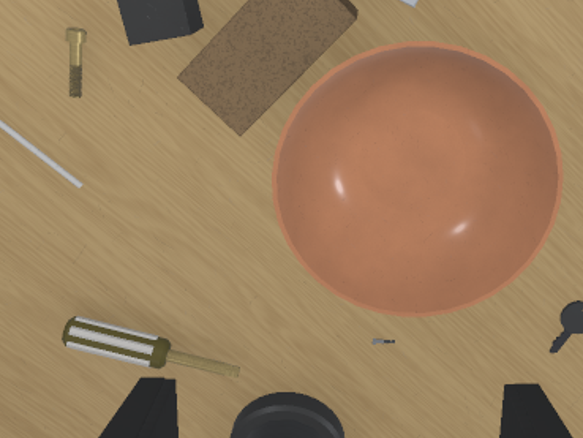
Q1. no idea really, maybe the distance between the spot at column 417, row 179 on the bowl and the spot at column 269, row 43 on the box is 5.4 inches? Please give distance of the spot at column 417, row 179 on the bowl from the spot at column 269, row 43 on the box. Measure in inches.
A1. 5.6

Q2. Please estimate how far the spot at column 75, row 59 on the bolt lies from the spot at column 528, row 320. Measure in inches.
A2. 14.2

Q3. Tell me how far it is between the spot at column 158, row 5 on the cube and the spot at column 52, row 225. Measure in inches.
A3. 7.4

